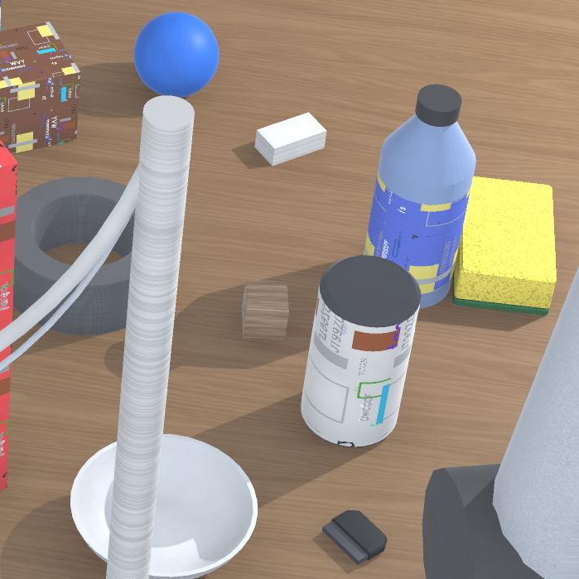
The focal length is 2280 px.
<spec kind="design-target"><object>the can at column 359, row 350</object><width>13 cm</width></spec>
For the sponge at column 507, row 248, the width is 7 cm.
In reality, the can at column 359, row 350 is 6 cm wide.
